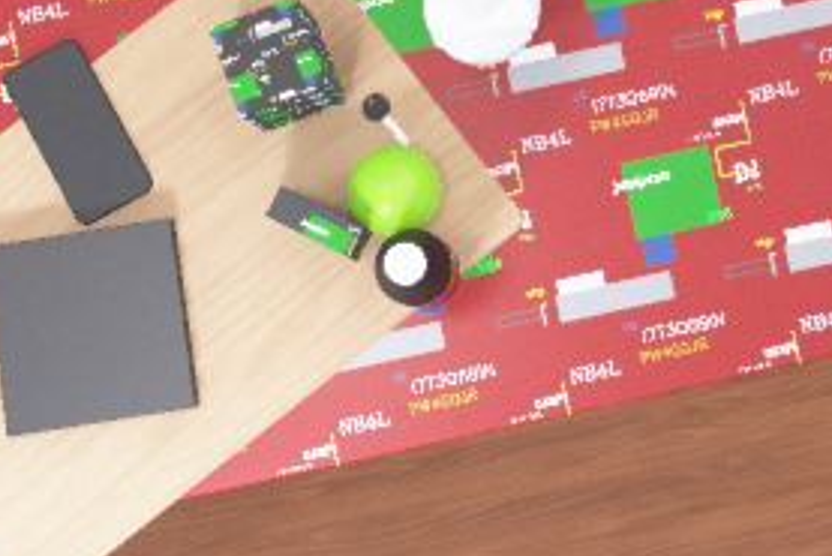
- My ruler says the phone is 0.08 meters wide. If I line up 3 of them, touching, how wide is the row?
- 0.24 meters.
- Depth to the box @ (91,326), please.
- About 2.89 meters.
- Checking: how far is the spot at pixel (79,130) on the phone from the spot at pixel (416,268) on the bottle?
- About 0.43 meters.
